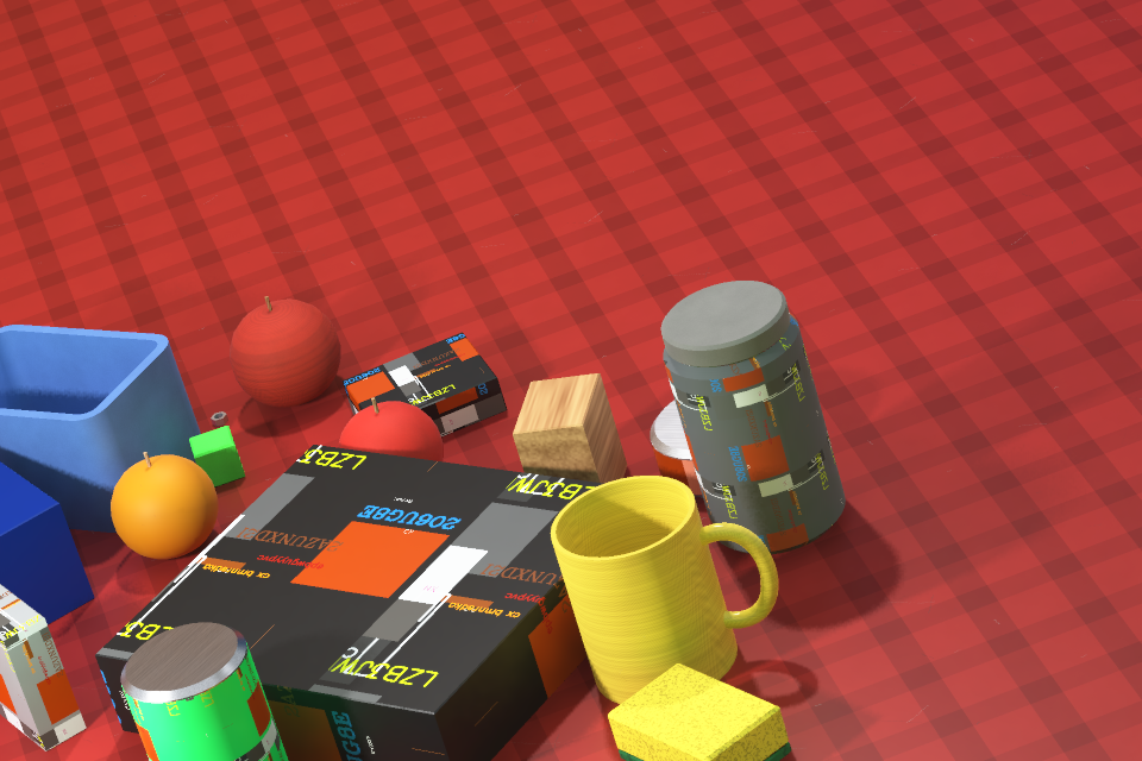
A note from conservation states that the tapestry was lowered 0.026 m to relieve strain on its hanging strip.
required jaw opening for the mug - 0.1 m
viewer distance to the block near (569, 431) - 2.8 m
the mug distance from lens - 2.6 m
